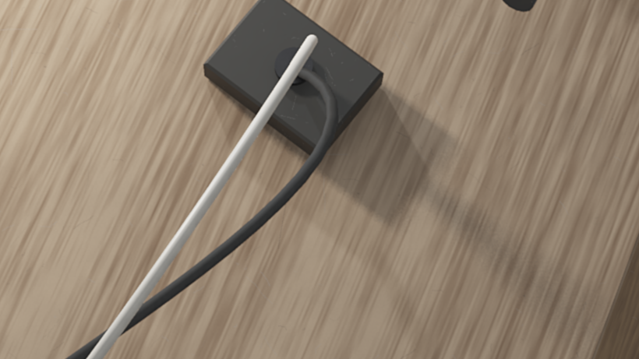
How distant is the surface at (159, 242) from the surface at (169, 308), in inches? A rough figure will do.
About 2 inches.

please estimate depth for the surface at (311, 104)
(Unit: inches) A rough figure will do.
It's roughly 45 inches from the lens.

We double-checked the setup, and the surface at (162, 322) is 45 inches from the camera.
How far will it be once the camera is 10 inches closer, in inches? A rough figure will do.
That would be 35 inches.

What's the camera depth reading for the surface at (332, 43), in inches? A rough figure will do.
46 inches.

